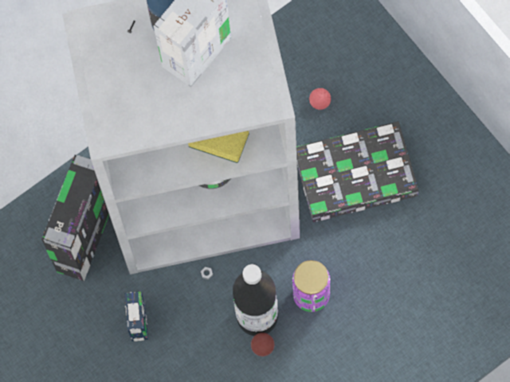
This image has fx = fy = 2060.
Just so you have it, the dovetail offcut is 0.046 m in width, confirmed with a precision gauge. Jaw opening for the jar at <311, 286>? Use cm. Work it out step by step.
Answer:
Distance from the camera: about 368.2 cm
Edges: (293, 286), (329, 286)
Apparent size = 329 - 293 = 36 px
Real size = distance from the camera * apparent size / focal length = 368.2 * 36 / 2060 = 6.4 cm
